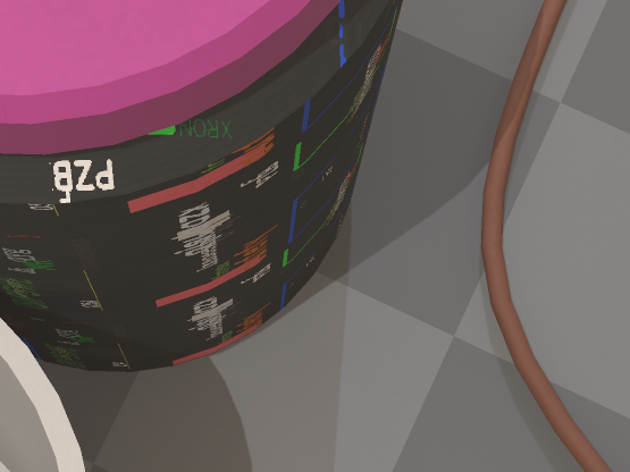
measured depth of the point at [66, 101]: 16 centimetres
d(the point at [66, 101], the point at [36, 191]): 2 centimetres
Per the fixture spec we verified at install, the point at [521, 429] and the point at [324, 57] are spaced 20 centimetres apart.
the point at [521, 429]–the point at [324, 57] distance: 20 centimetres
